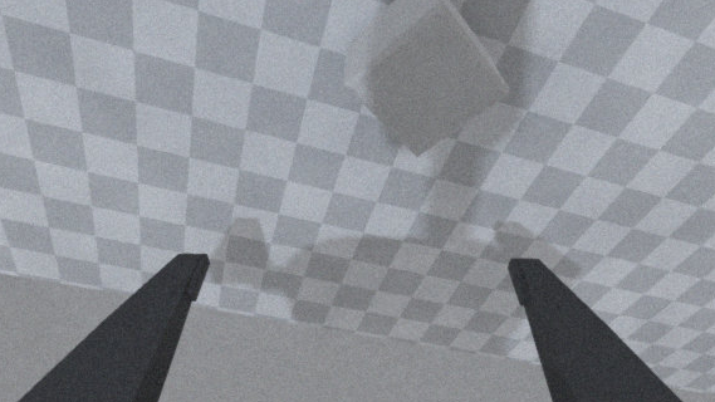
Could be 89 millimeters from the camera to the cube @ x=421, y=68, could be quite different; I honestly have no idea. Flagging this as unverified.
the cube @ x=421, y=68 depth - 104 millimeters
